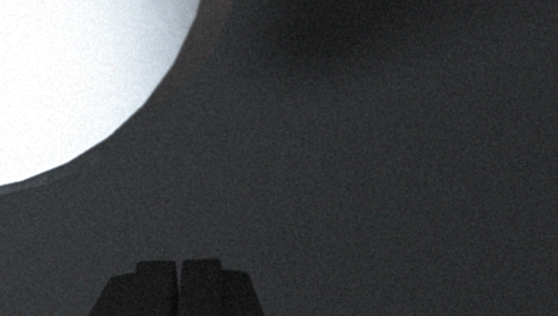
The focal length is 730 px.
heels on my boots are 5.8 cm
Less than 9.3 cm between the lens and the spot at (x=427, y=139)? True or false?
false
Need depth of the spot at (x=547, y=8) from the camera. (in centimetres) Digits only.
12.1
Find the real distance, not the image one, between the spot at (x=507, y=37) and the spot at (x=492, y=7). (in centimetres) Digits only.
0.6
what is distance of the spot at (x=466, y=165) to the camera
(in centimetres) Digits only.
13.8
